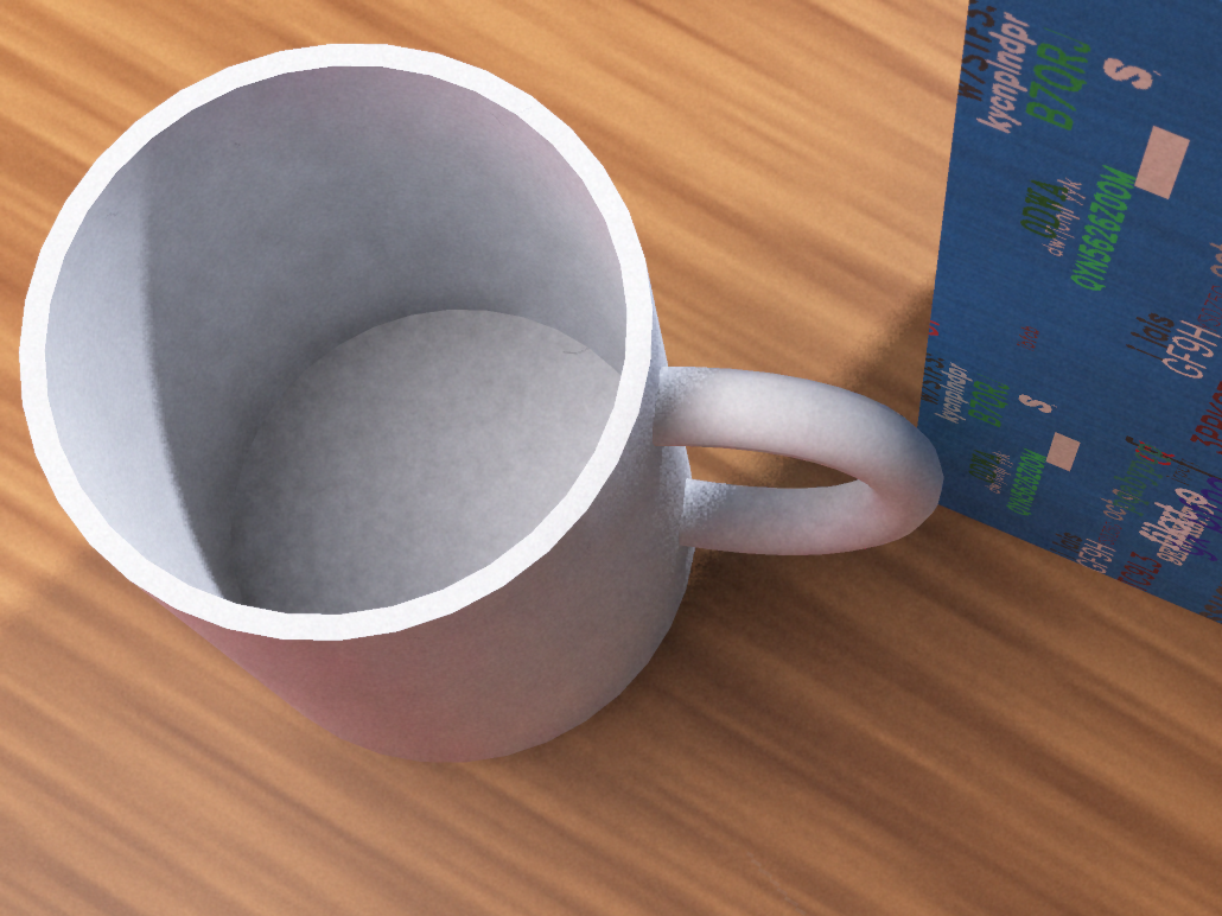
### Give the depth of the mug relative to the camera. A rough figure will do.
~0.36 meters

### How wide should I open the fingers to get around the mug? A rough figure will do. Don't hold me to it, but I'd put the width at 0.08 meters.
~0.07 meters

